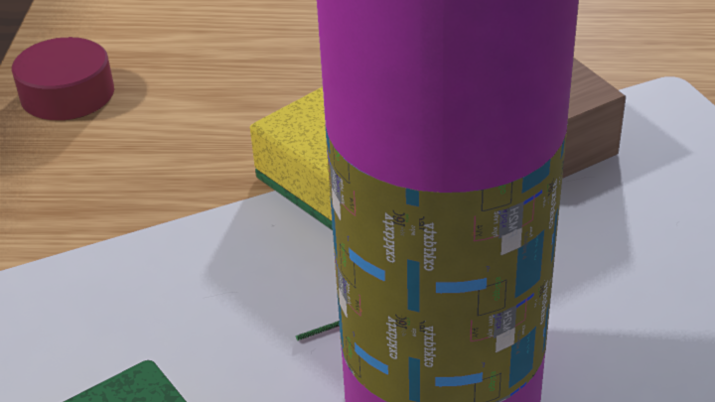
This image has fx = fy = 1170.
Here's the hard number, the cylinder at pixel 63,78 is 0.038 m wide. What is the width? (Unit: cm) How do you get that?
Actual span ≈ 3.8 cm (as stated)
So the width is 3.8 cm.
